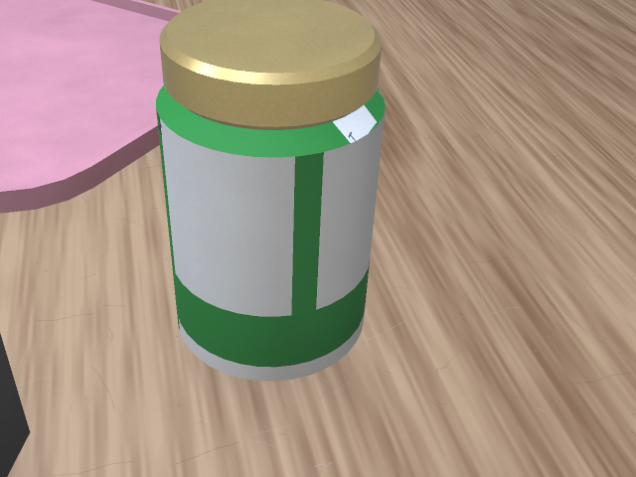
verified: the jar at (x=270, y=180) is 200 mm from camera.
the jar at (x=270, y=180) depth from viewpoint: 200 mm.
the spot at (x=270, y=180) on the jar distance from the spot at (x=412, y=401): 97 mm.
